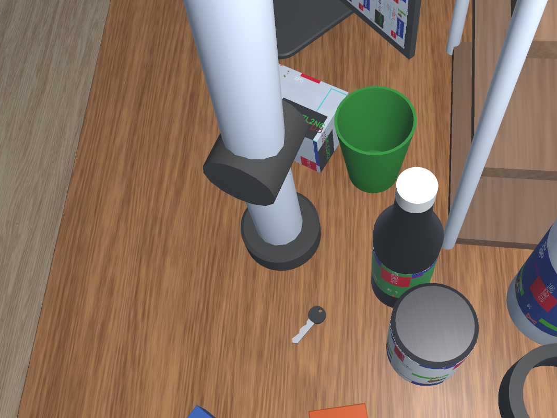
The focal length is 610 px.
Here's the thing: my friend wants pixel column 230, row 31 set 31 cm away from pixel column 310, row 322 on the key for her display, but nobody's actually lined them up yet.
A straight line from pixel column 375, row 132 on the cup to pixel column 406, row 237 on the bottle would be 23 cm long.
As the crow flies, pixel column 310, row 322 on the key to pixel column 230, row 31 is 38 cm.
